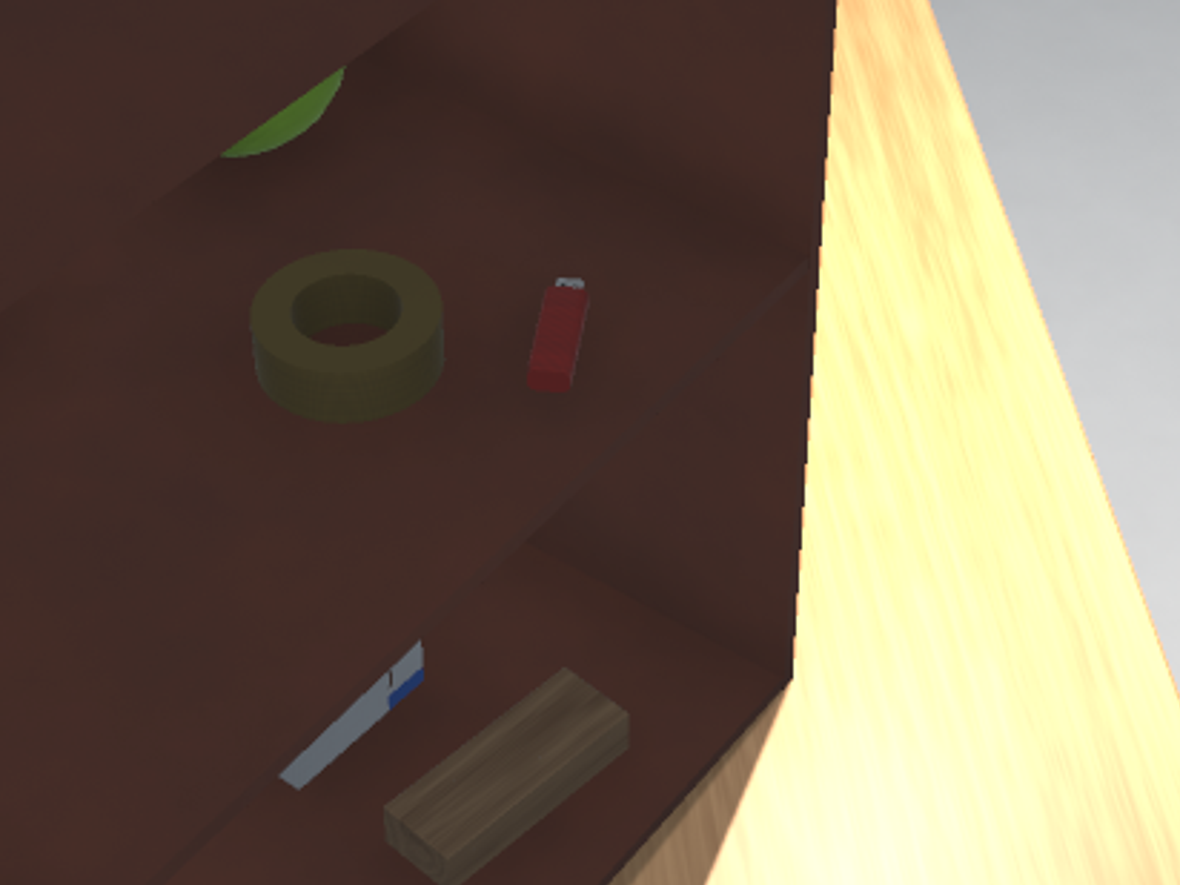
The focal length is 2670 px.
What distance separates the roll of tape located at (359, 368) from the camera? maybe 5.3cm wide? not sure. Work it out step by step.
Actual span ≈ 5.4 cm
Endpoints: (253, 336), (442, 336)
Span in pixels = 442 - 253 = 189 px
Distance = focal length × actual span / span in pixels = 2670 × 5.4 / 189 = 76.3 cm
